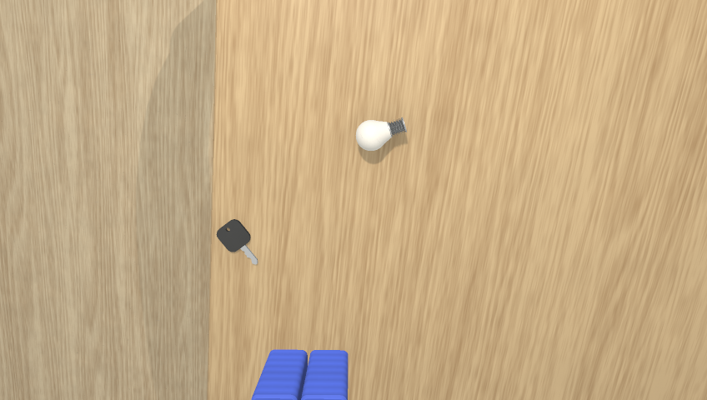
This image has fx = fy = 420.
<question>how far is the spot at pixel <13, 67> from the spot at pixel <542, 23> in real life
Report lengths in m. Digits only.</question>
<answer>1.447</answer>
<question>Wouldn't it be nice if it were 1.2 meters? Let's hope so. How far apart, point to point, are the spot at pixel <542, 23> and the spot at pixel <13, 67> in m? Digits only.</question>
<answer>1.447</answer>
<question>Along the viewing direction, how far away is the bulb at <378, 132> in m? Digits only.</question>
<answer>0.353</answer>
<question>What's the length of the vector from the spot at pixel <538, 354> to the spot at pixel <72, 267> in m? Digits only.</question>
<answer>1.433</answer>
